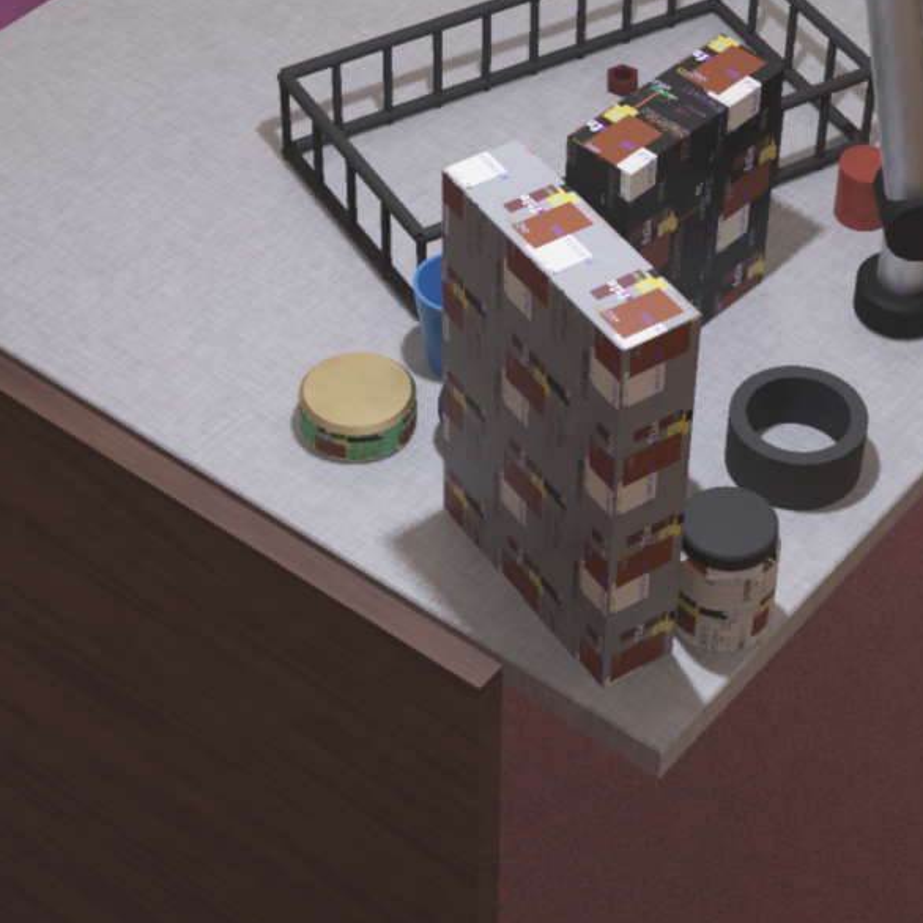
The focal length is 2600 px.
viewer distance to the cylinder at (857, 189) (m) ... 2.06
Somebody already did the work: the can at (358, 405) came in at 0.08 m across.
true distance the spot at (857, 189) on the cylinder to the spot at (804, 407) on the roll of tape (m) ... 0.22
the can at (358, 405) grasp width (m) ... 0.08
